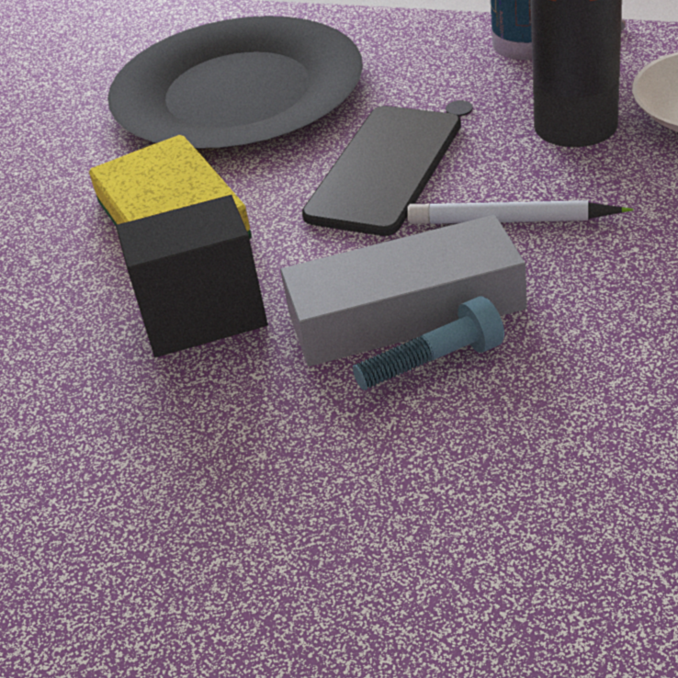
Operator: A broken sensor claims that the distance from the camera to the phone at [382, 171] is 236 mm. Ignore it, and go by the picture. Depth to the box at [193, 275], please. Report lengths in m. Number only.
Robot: 0.702
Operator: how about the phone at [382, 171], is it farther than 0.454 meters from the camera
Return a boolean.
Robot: True
